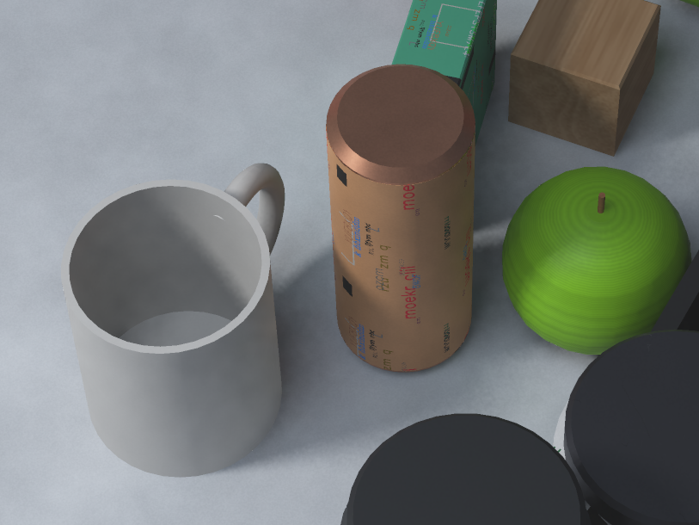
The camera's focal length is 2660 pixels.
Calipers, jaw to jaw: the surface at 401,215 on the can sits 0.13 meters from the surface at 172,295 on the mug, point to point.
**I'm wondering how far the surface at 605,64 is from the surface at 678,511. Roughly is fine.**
~0.24 meters

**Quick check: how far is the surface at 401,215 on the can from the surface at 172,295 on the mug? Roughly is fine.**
0.13 meters

